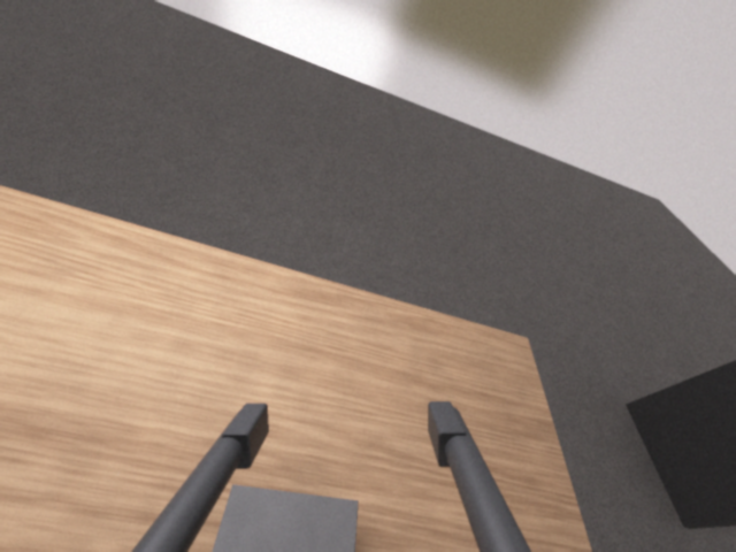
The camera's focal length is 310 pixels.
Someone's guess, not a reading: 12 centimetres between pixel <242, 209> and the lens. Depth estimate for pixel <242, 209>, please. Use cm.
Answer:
Approx. 177.7 centimetres.
